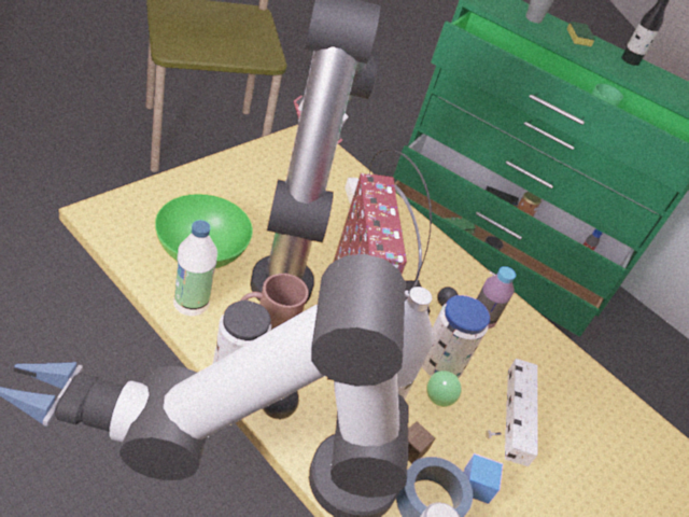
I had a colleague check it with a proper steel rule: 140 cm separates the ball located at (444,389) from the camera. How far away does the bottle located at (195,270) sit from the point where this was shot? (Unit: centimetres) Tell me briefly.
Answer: 137.4 cm from the camera.
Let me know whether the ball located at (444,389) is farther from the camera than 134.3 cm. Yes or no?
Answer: yes
